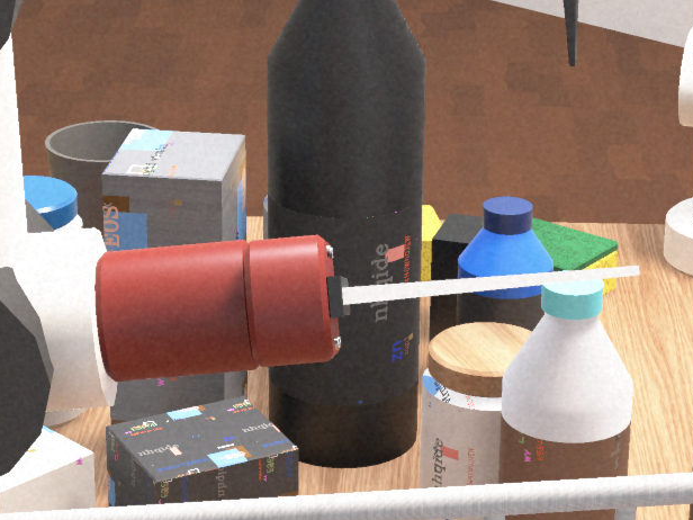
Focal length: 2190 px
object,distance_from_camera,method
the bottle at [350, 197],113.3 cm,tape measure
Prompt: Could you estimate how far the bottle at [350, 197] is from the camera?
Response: No need to estimate: it's 113.3 cm.

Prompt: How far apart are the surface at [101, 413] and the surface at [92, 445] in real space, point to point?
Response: Straight line: 3.8 cm.

